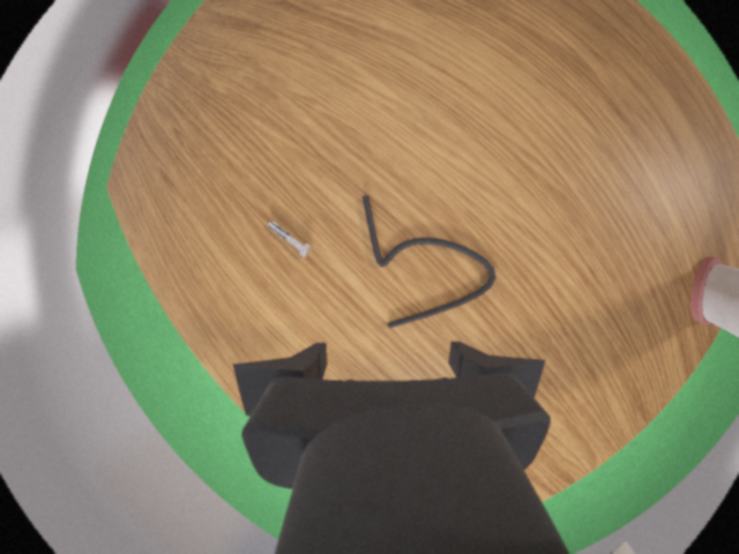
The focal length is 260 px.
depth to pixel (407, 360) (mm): 256
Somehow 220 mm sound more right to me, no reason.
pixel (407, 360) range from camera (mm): 256
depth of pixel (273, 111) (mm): 244
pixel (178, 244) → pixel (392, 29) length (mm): 406
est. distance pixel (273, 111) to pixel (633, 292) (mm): 452
